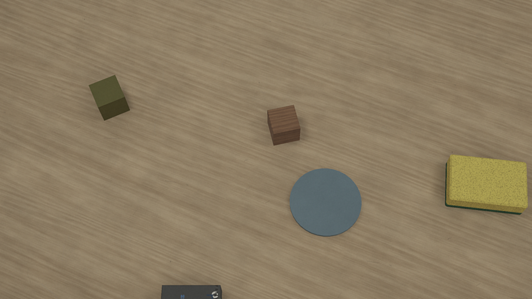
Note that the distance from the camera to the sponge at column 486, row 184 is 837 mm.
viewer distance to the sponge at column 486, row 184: 837 mm
